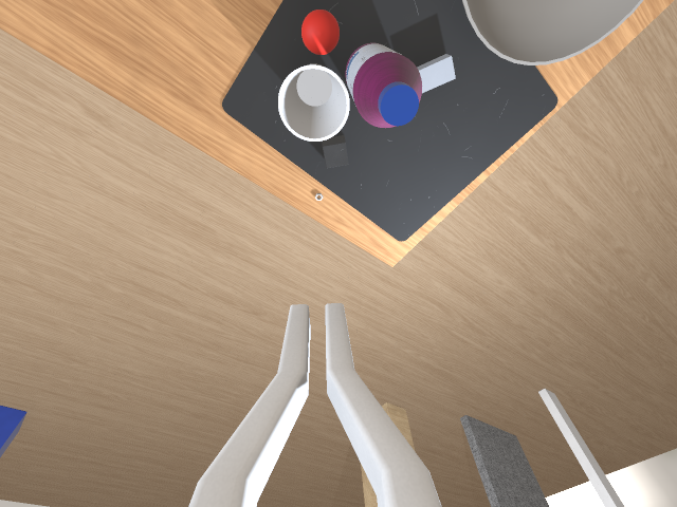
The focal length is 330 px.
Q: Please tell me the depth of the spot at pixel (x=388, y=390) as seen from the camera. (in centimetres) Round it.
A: Roughly 223cm
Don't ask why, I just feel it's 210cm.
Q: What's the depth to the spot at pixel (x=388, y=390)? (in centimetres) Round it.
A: Roughly 223cm
